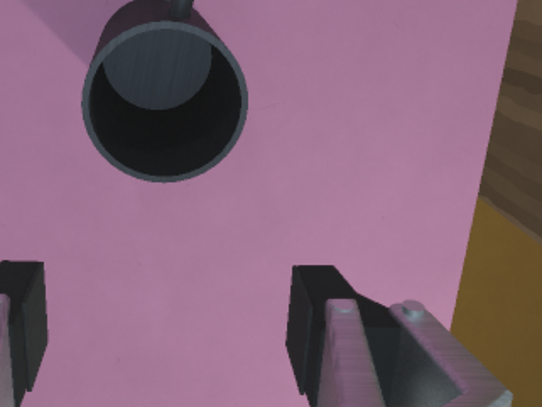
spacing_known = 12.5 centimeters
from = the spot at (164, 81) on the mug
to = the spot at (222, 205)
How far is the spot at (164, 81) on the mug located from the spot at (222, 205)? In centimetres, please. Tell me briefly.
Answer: It's 12.5 centimeters.
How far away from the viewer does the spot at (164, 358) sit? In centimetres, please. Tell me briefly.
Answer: 58.1 centimeters.
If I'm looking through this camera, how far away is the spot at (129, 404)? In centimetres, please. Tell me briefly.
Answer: The camera is 59.6 centimeters from the spot at (129, 404).
